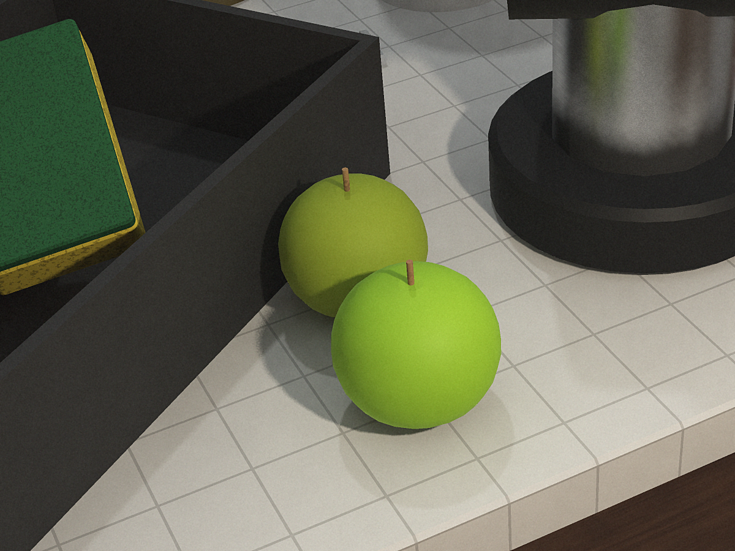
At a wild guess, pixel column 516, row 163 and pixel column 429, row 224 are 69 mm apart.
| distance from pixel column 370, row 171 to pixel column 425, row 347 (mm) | 179 |
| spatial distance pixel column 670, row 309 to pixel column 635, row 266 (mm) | 25 |
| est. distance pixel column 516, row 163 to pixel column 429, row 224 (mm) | 53 |
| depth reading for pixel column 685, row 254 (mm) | 597 |
